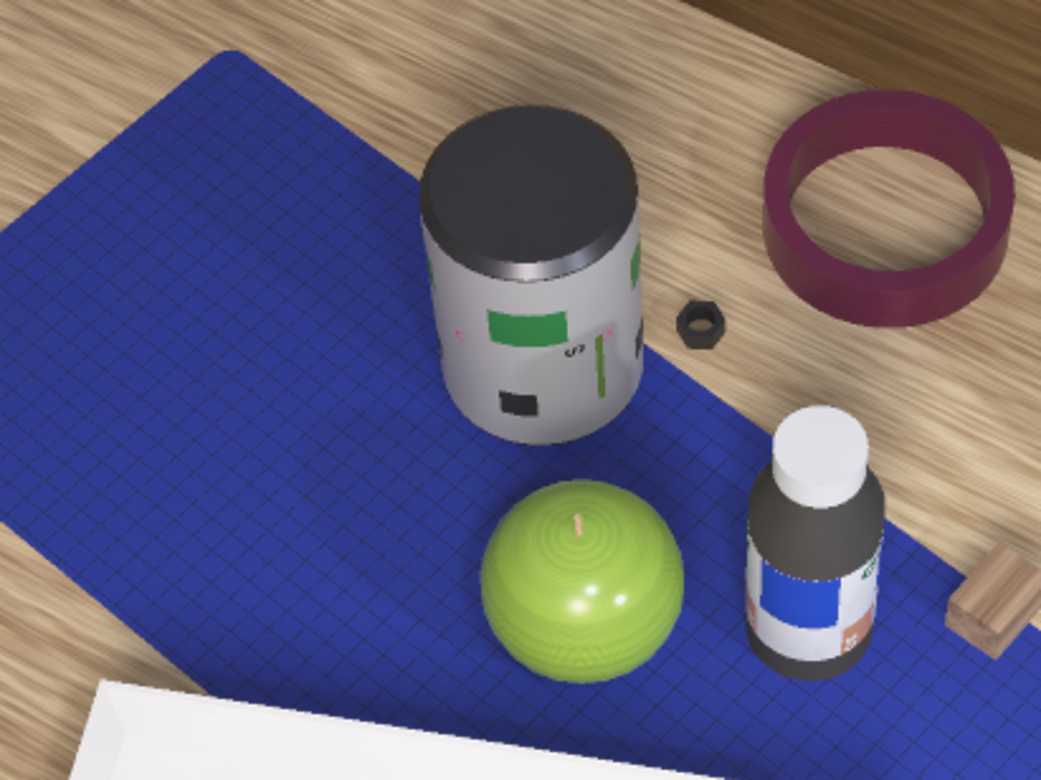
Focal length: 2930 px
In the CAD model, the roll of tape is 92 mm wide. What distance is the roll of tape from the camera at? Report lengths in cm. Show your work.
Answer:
True size ≈ 9.2 cm (your figure)
Opposite edges: (763, 208), (1011, 208)
Size in the image = 1011 − 763 = 248 px
Depth = focal length × true size ÷ size in the image = 2930 × 9.2 ÷ 248 = 108.7 cm
